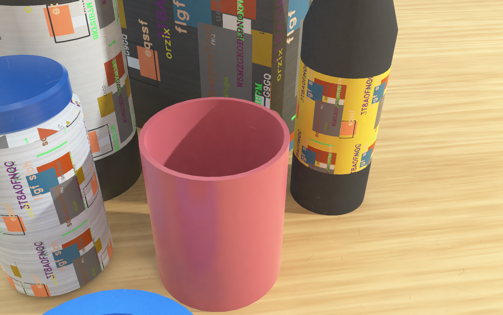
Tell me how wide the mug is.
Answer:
7.8 cm
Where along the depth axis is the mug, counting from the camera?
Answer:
24 cm
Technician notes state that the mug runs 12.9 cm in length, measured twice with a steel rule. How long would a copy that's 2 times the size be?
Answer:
25.8 cm
